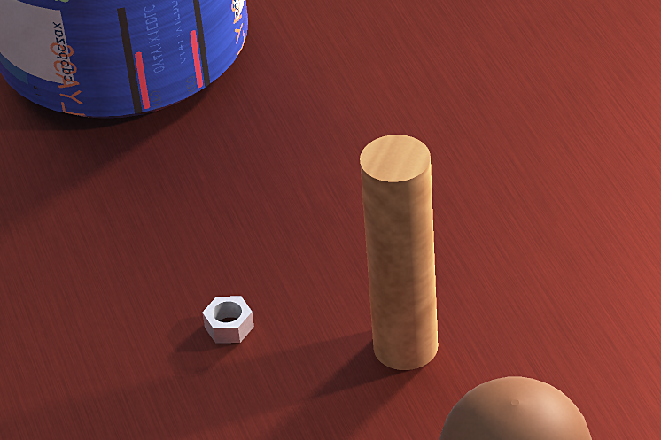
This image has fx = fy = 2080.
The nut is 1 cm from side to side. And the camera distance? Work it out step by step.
Actual size = 1.0 cm (given)
Edges: (204, 320), (253, 318)
Size in the image = sqrt((253 - 204)^2 + (320 - 318)^2) = 49 px
Depth = focal length * actual size / size in the image = 2080 * 1.0 / 49 = 42.4 cm
